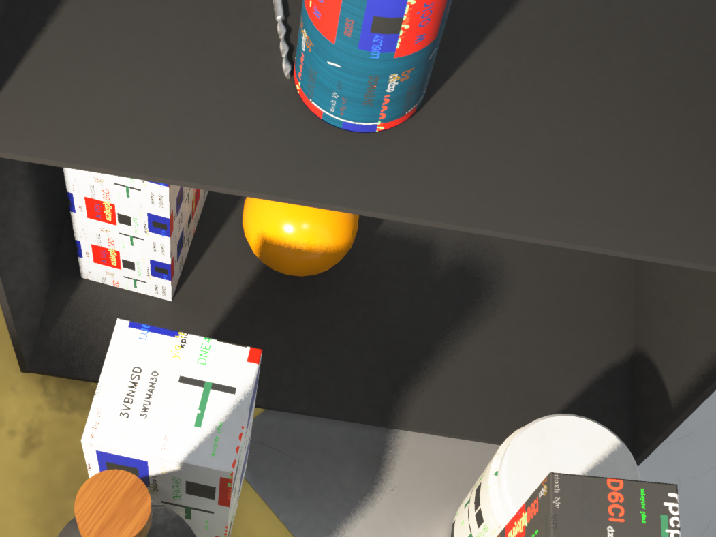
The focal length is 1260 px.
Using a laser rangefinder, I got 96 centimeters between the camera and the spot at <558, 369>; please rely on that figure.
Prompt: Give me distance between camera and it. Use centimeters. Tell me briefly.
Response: 96 centimeters.

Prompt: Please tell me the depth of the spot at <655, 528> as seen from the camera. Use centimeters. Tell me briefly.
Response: 57.1 centimeters.

